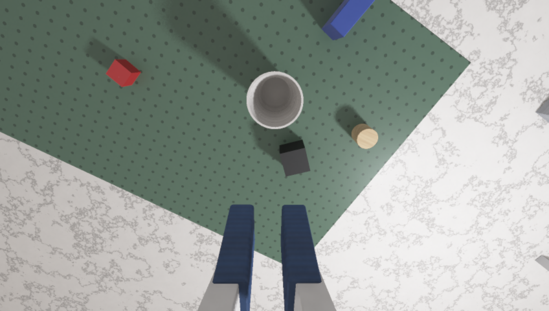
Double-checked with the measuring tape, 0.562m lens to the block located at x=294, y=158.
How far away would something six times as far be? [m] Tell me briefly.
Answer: That would be 3.372m.
